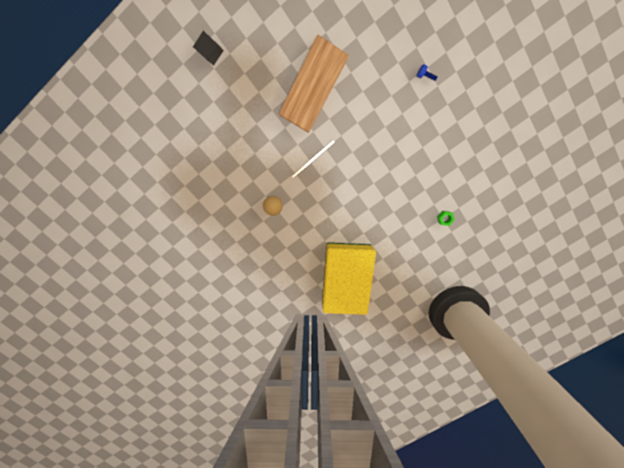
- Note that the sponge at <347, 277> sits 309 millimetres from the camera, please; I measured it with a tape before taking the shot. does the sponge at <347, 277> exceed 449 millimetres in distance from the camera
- No
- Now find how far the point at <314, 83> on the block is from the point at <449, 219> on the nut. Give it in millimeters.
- 205 millimetres
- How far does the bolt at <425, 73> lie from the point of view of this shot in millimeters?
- 258 millimetres
